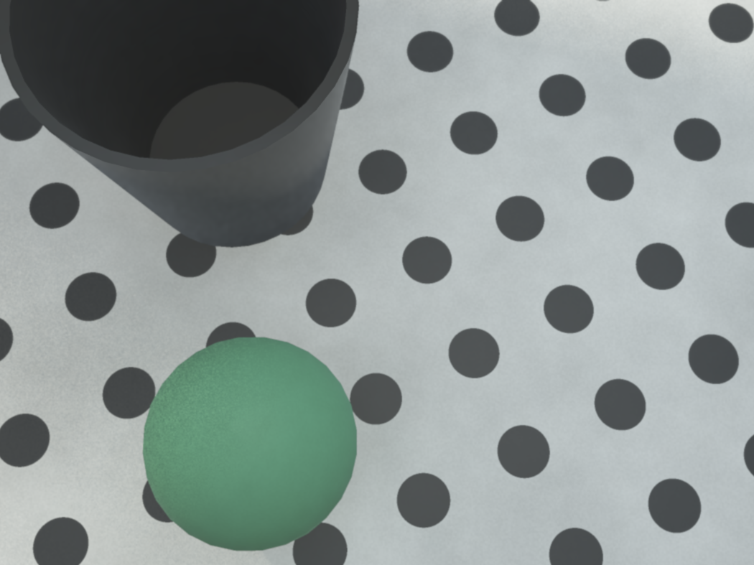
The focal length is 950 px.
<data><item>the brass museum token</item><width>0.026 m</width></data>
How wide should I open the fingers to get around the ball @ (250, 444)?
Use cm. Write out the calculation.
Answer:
Distance from the camera ~ 24.3 cm
Endpoints: (143, 444), (356, 444)
Size in pixels = 356 - 143 = 213 px
True size = distance from the camera * size in pixels / focal length = 24.3 * 213 / 950 = 5.4 cm
